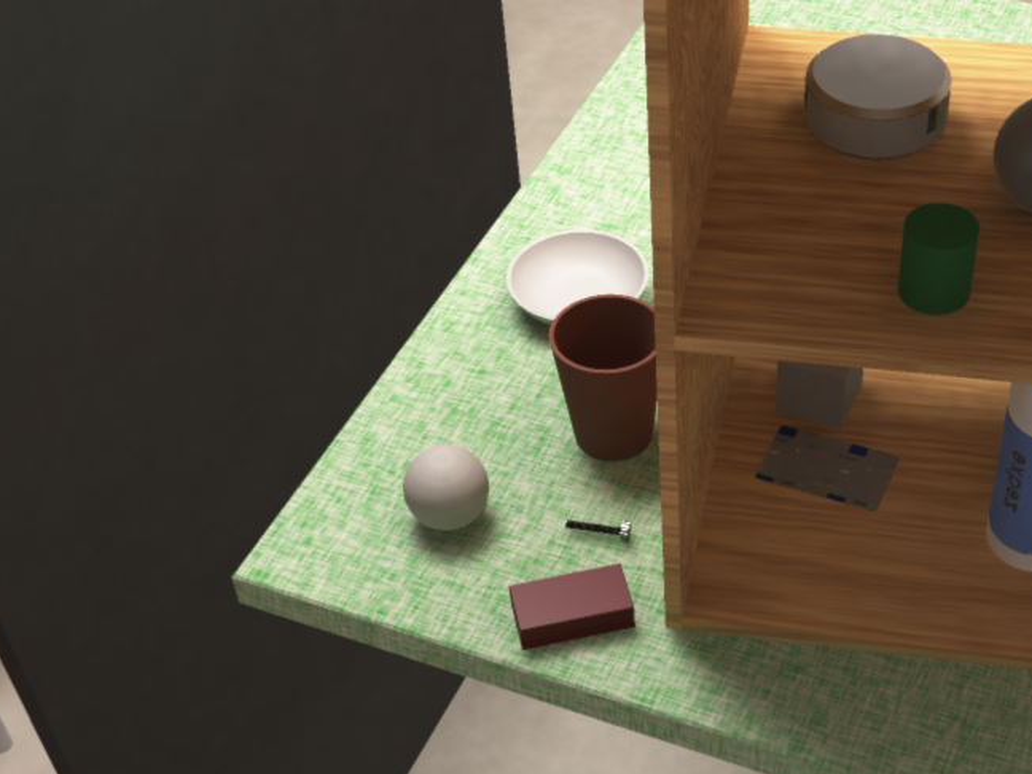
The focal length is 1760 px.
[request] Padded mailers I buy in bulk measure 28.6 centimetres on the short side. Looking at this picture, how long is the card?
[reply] 8.4 centimetres
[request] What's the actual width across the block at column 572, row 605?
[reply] 4.3 centimetres
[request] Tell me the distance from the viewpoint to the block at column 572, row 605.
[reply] 110.3 centimetres
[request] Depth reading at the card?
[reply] 119 centimetres
